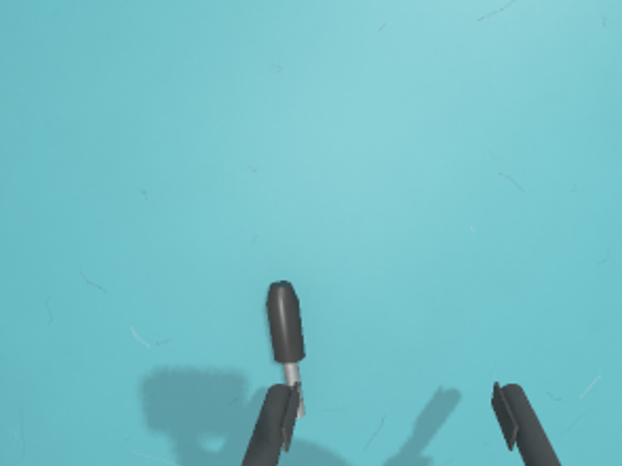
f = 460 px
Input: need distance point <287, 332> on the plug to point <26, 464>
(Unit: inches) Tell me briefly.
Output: Straight line: 8.2 inches.
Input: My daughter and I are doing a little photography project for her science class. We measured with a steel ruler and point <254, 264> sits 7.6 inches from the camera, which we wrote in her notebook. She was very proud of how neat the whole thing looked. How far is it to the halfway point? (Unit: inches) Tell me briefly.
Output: That comes to 3.8 inches.
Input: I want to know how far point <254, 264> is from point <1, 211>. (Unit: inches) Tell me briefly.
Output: I get 5.4 inches.
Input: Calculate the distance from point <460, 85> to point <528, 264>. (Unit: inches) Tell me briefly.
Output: Straight line: 3.2 inches.
